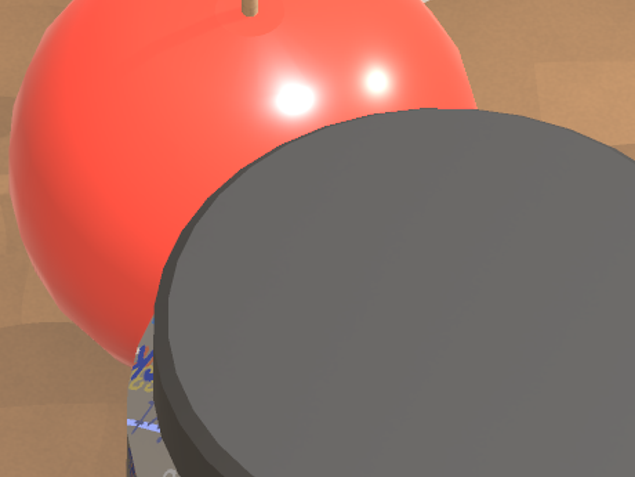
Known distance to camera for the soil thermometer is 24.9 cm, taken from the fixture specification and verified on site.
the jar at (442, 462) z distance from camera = 101.3 cm
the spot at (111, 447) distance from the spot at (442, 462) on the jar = 17.3 cm
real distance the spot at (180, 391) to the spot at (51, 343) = 17.3 cm
